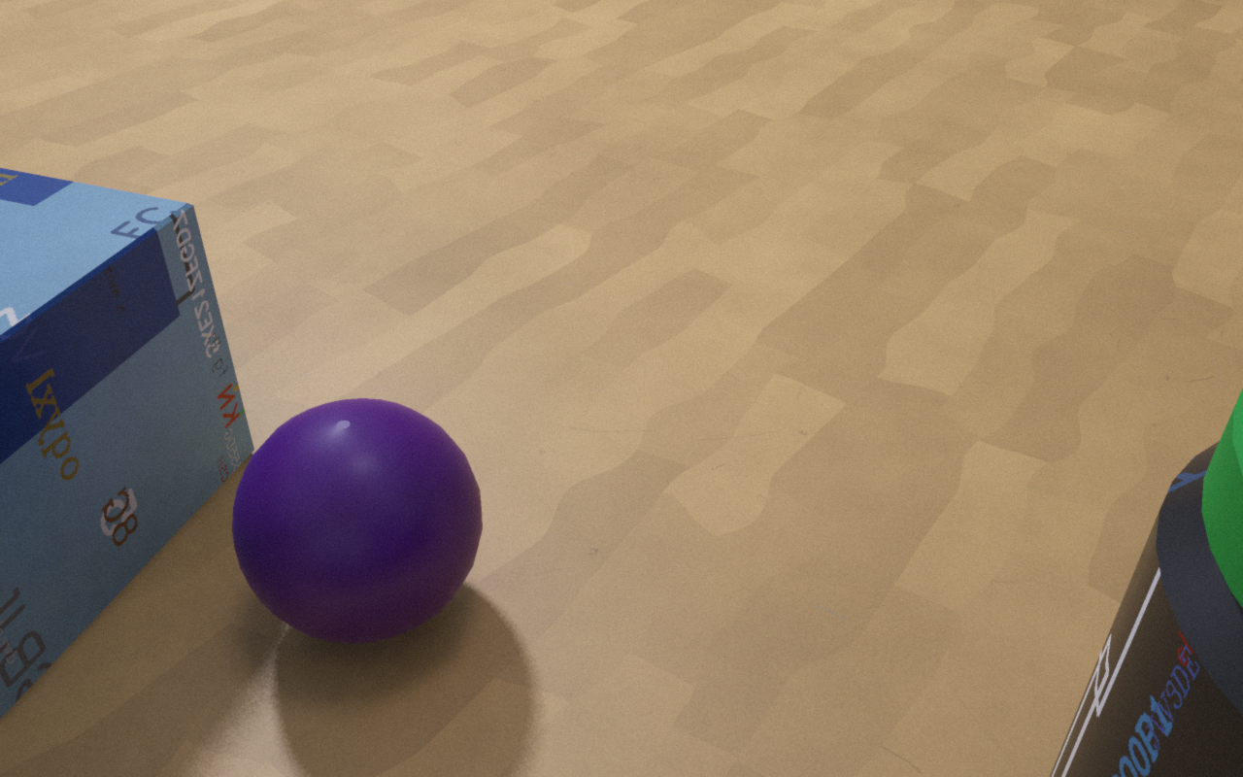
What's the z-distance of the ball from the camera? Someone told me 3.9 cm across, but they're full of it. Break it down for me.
True size ≈ 4.7 cm
Edges: (232, 520), (482, 520)
Size in pixels = 482 - 232 = 250 px
Focal length ≈ 1100 px
Distance from the camera = focal length · true size / size in pixels = 1100 · 4.7 / 250 = 20.7 cm
